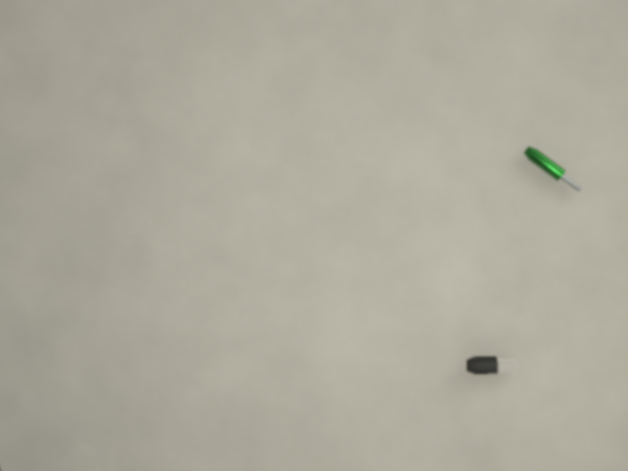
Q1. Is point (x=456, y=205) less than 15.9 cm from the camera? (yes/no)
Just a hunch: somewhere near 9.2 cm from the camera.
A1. no

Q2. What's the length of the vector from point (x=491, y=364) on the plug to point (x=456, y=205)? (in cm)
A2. Approximately 12.8 cm.

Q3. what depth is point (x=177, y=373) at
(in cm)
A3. Close to 44.5 cm.

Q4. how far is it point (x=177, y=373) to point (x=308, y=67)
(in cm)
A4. Estimated: 27.2 cm.

